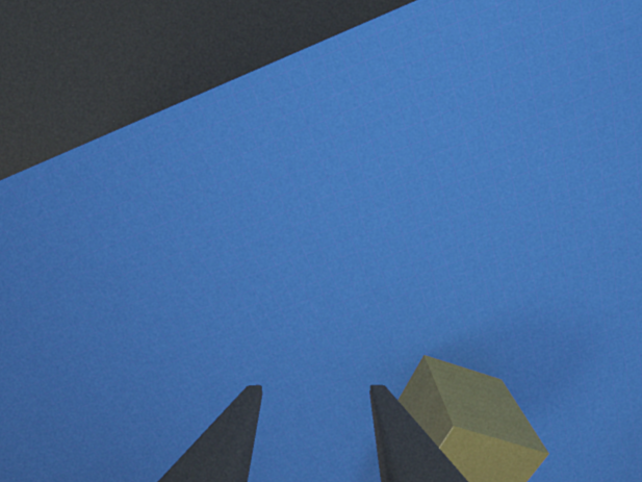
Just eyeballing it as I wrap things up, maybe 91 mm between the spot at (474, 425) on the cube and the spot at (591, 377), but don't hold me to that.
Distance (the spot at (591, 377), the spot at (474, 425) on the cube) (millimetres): 111
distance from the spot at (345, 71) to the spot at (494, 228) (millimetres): 114
